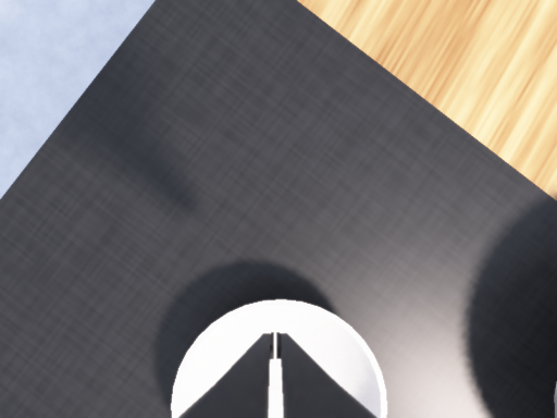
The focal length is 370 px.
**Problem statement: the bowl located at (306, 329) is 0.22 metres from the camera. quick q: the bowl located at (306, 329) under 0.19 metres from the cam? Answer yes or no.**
no

